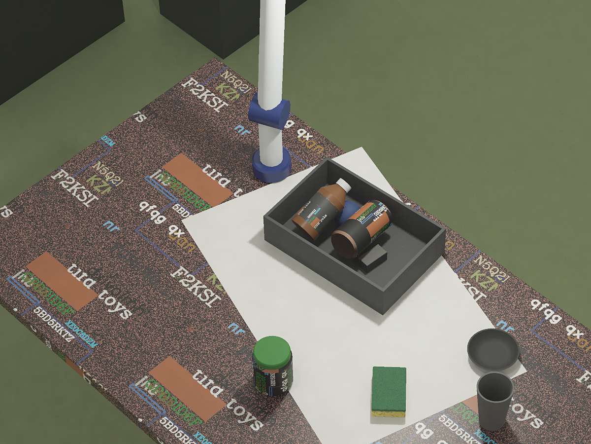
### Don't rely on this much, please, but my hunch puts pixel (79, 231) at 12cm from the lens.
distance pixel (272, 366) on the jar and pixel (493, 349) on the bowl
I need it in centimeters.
44

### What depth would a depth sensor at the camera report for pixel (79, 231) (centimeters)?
371

